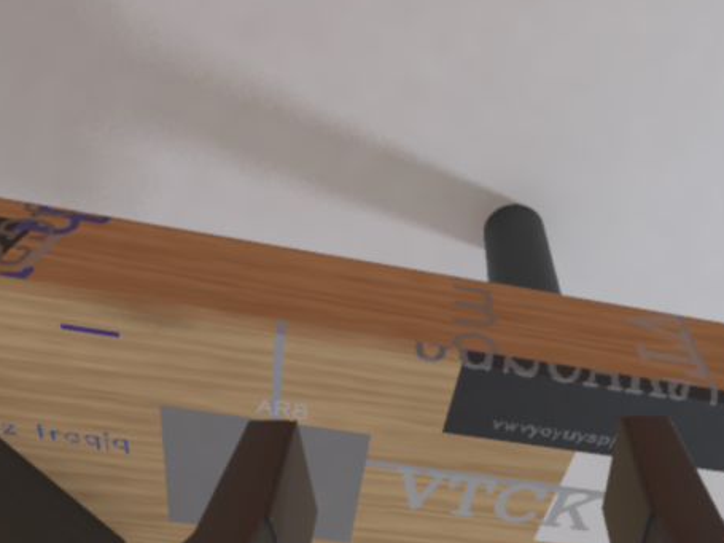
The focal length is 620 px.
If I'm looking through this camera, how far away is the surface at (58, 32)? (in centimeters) 82.9
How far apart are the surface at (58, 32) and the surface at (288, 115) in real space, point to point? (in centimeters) 28.5
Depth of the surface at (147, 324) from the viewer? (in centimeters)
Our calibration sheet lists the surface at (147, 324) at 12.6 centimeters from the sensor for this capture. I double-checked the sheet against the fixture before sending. 12.6
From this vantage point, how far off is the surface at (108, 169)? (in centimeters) 92.8
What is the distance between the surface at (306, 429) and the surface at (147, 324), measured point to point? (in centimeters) 3.9
